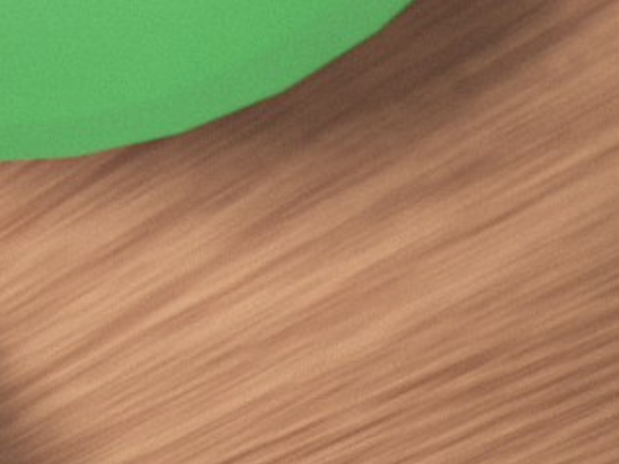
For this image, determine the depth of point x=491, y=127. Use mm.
101
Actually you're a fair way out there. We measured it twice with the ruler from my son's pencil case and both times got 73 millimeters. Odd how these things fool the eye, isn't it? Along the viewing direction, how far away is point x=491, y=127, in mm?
73
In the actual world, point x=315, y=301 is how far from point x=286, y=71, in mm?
40
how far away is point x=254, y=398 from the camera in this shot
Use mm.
92
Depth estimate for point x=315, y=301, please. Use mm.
85
